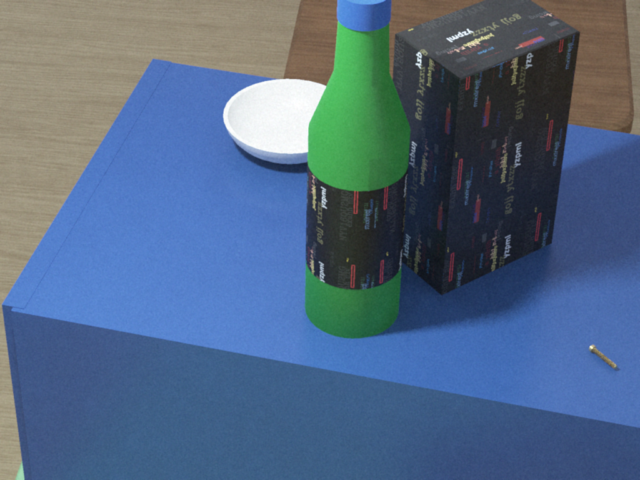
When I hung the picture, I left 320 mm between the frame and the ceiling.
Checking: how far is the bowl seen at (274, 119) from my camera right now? 1228 mm.
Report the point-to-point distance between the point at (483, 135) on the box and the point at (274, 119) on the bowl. 247 mm.
